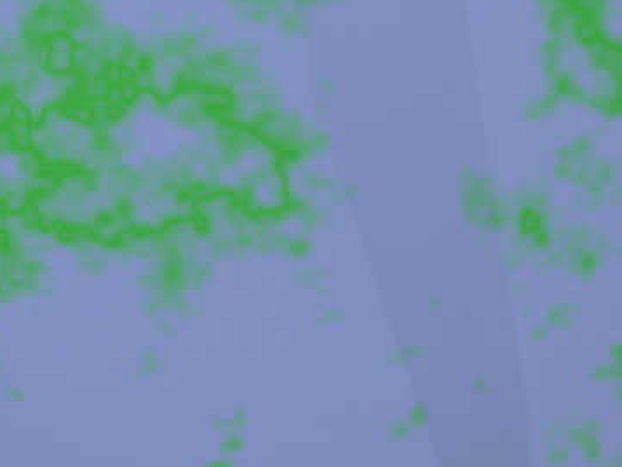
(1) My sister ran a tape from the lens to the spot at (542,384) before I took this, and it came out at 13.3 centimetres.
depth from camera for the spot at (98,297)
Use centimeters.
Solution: roughly 12.2 centimetres
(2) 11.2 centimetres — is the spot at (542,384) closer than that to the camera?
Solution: no
